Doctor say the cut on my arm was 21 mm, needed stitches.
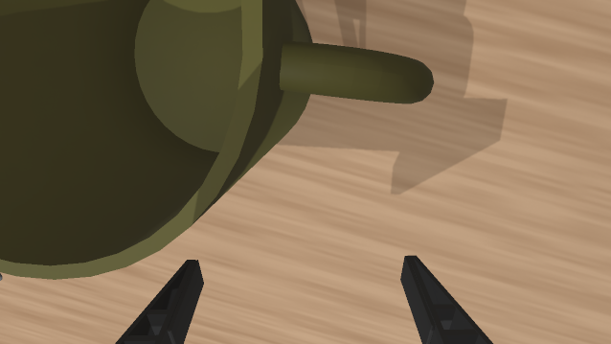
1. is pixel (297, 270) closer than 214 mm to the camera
Yes.
